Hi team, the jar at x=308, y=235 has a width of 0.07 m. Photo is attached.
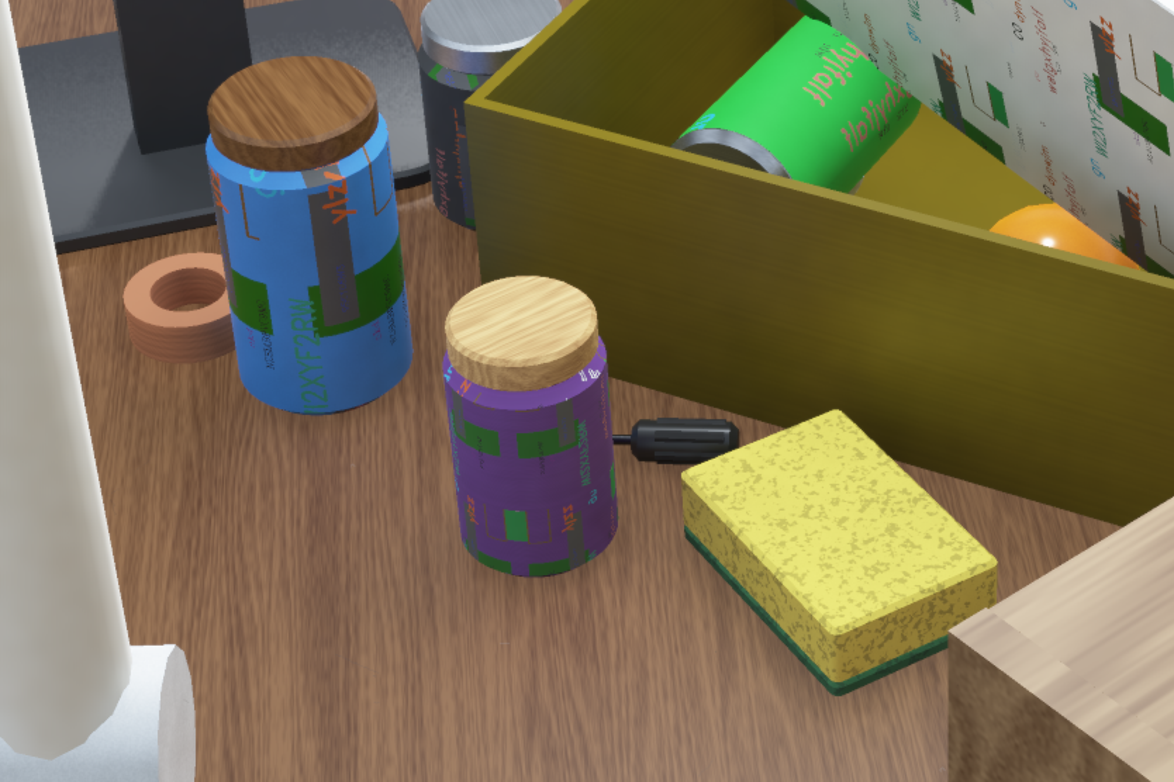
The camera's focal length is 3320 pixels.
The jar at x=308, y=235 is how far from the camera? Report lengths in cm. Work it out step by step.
Physical size = 7.0 cm (your figure)
Edges: (221, 248), (398, 223)
Size in the image = √((398 - 221)² + (248 - 223)²) = 179 px
Depth = focal length · physical size / size in the image = 3320 · 7.0 / 179 = 129.8 cm
